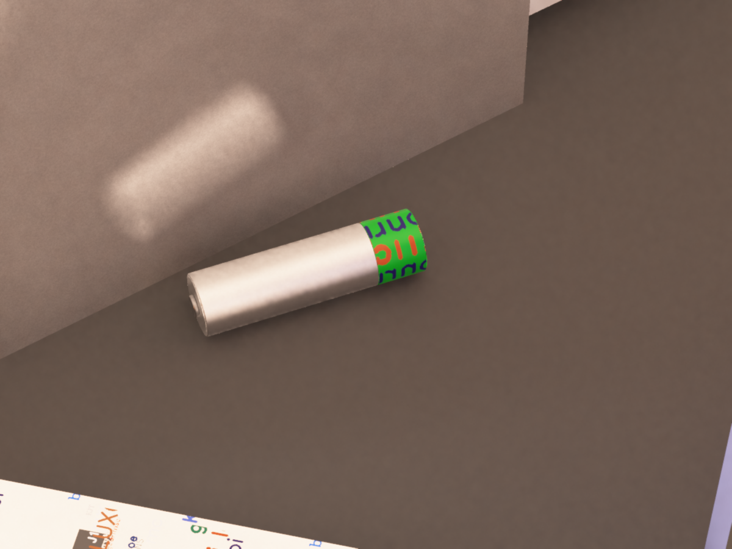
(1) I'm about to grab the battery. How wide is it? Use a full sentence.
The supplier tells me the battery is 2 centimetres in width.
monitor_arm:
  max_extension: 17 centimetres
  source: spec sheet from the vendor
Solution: The battery measures 2 centimetres across.
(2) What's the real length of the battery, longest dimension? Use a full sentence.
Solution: The longest visible dimension of the battery is 7.5 centimetres.
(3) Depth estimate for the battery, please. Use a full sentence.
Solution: The distance from the camera to the battery is 68 centimetres.
